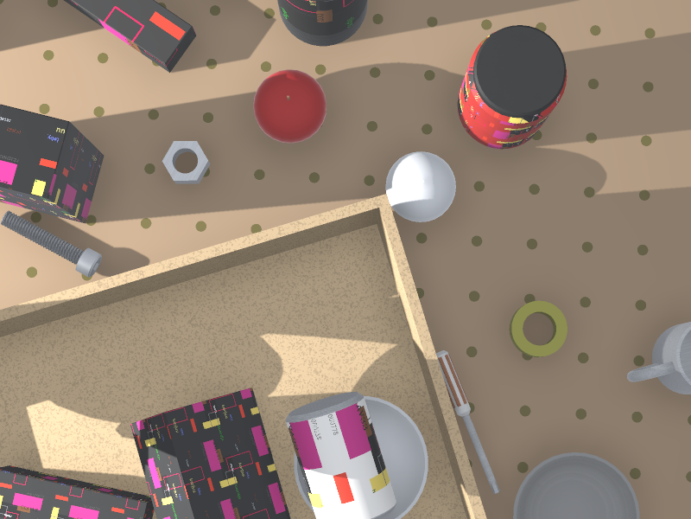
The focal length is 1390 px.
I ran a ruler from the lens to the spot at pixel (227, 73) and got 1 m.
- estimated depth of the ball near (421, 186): 0.9 m.
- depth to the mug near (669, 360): 0.9 m.
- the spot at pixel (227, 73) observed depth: 1 m.
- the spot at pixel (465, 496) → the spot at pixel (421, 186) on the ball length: 0.2 m.
